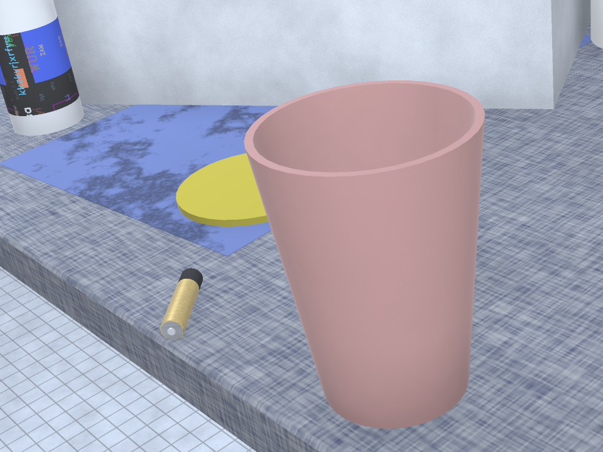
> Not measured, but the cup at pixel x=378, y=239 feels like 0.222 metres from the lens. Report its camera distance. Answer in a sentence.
The camera is separated from the cup at pixel x=378, y=239 by 0.291 metres.
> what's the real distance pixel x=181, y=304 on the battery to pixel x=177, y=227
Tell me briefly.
Straight-line distance, pixel x=181, y=304 on the battery to pixel x=177, y=227: 0.096 metres.
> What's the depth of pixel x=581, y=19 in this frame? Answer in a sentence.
In camera coordinates, pixel x=581, y=19 has a depth of 0.669 metres.
